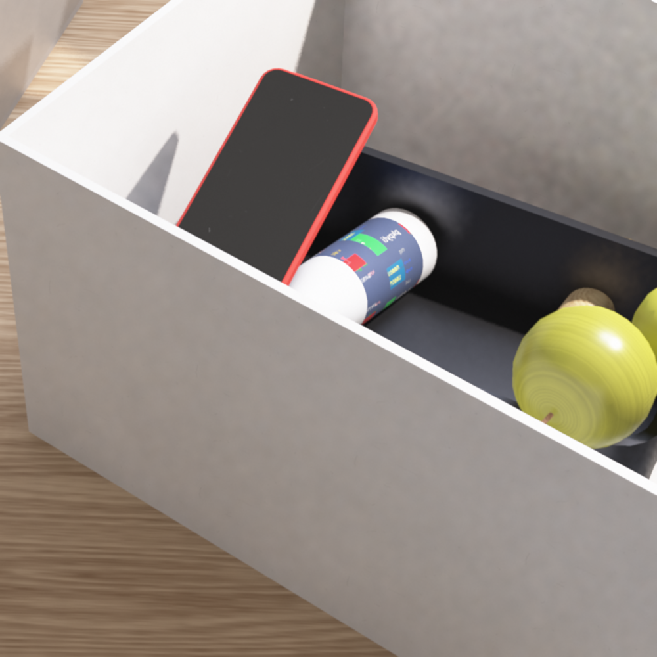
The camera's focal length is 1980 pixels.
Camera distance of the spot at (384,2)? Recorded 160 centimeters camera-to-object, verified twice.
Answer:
160 centimeters
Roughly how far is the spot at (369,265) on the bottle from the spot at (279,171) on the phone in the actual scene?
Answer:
About 11 centimeters
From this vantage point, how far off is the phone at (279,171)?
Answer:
About 140.9 centimeters
